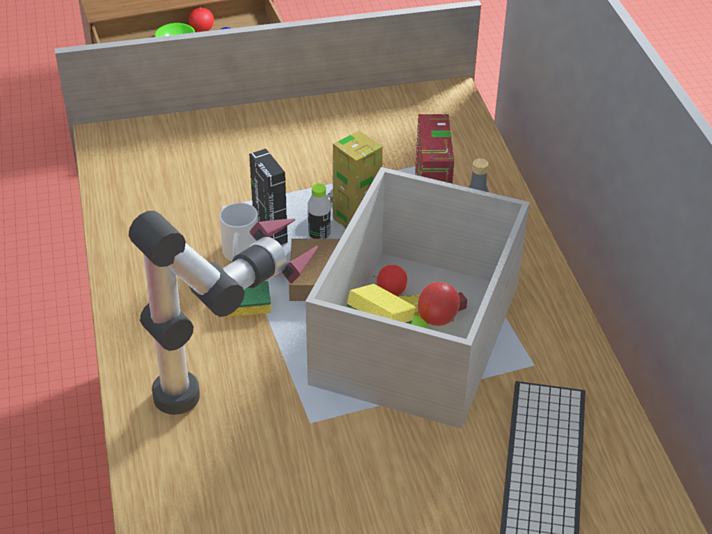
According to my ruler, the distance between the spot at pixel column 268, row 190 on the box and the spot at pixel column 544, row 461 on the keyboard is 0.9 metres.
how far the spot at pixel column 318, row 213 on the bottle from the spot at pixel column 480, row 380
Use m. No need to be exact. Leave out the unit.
0.6

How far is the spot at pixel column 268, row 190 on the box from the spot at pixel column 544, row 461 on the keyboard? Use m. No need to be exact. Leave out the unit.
0.9

